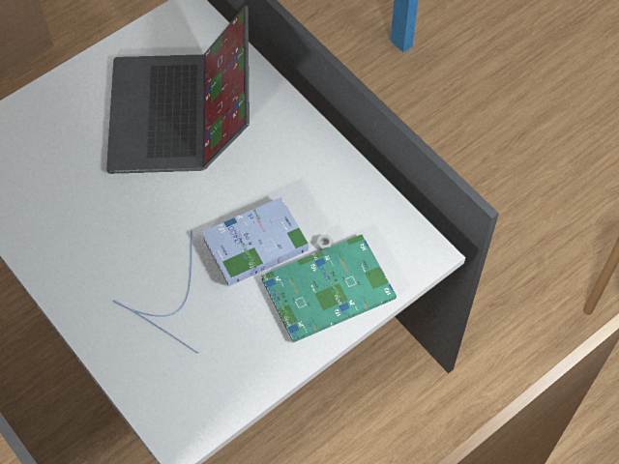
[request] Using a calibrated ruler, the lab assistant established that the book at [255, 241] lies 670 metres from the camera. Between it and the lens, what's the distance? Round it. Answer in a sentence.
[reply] It looks closer to 2.4 metres, so I'd double-check that 670 metres.
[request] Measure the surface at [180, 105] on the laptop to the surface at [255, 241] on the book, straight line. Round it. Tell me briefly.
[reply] Just about 0.4 metres.
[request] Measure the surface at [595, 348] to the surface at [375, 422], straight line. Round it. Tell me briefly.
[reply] roughly 1.1 metres
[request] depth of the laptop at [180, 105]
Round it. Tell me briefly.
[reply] About 2.6 metres from the camera.
